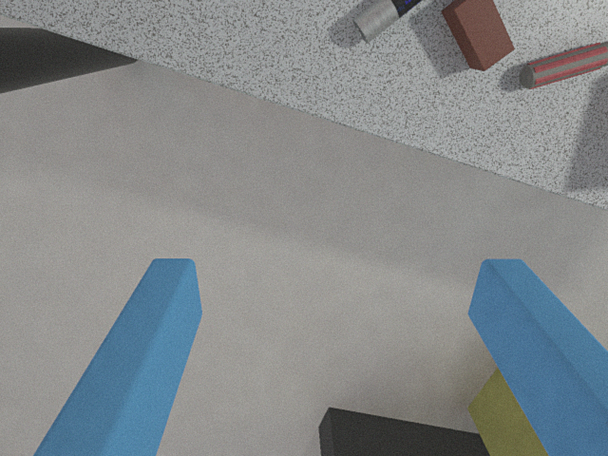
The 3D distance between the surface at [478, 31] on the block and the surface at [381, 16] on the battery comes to 7.3 centimeters.
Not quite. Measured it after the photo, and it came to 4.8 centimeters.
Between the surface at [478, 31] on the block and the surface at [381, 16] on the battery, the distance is 4.8 centimeters.
